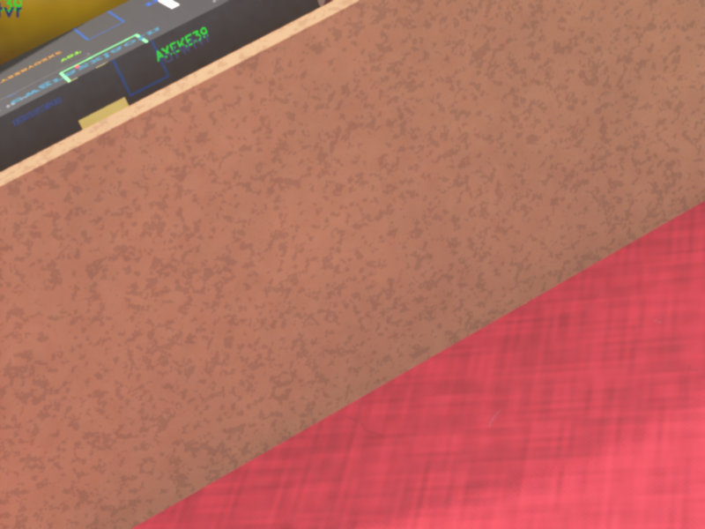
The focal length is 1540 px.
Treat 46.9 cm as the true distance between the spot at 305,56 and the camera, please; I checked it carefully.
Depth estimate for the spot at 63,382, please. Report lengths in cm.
Approx. 48.6 cm.
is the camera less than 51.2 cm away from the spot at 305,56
Yes.
